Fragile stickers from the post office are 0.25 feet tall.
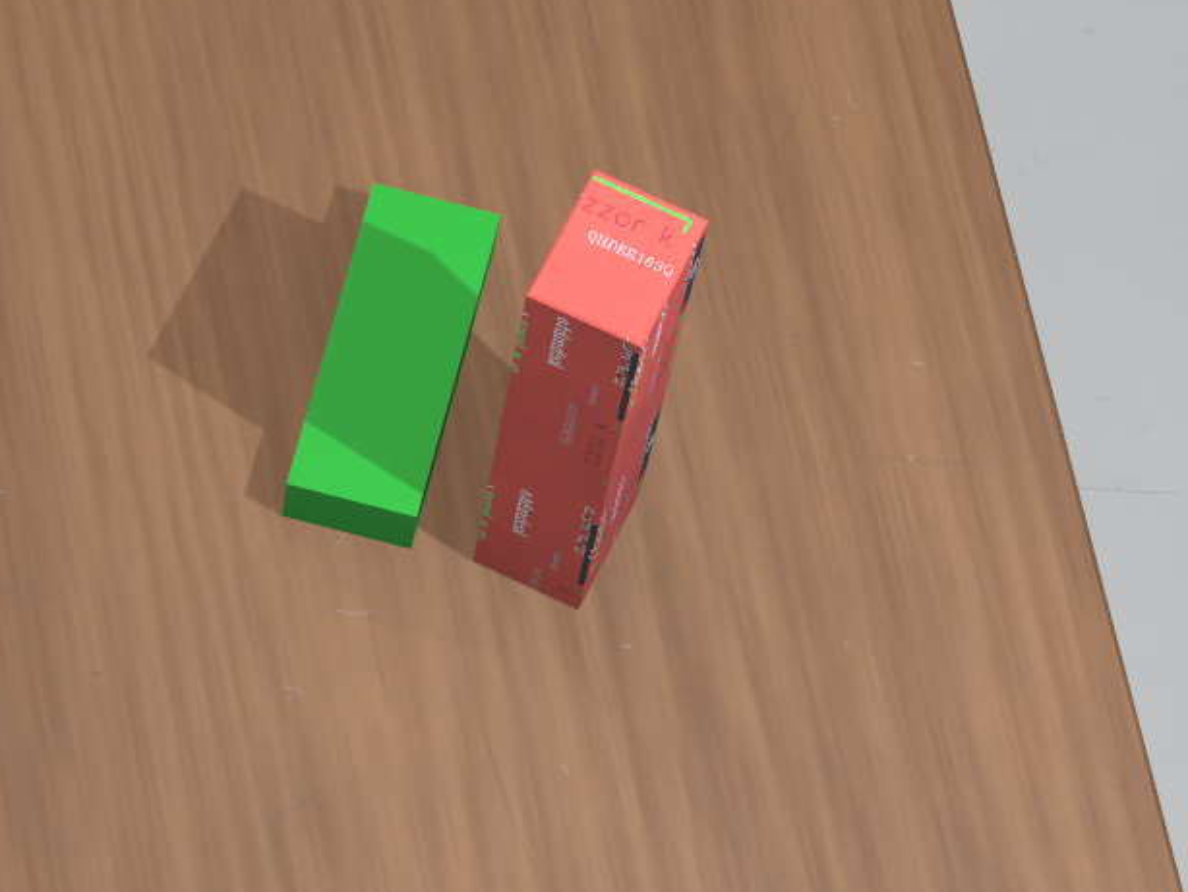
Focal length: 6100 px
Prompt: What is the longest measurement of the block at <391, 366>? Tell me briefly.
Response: It's 0.4 feet long.

